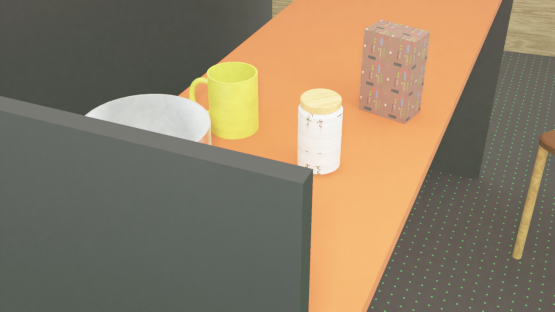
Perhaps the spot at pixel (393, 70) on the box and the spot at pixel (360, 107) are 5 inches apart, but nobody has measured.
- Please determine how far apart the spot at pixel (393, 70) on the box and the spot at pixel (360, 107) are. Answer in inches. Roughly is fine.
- Roughly 4 inches in a straight line.
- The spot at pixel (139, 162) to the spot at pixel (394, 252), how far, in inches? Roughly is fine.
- Roughly 72 inches.
